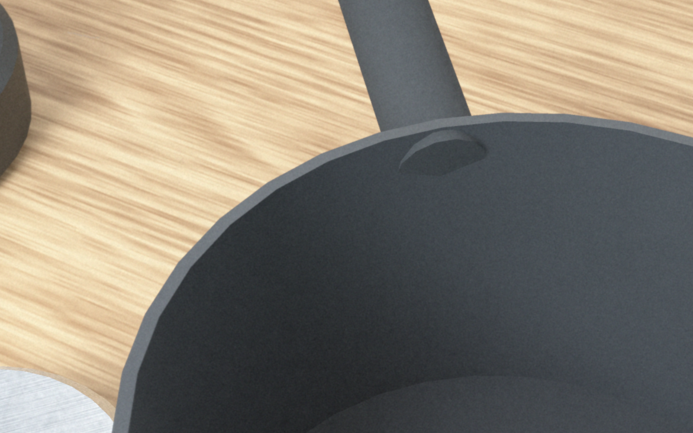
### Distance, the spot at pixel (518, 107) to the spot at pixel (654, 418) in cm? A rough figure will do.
Roughly 14 centimetres in a straight line.

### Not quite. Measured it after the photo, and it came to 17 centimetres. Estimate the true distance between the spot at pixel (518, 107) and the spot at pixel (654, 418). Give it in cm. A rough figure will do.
It's 17 centimetres, as stated.

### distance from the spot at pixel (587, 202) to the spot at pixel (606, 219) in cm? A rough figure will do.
Straight line: 1 centimetre.

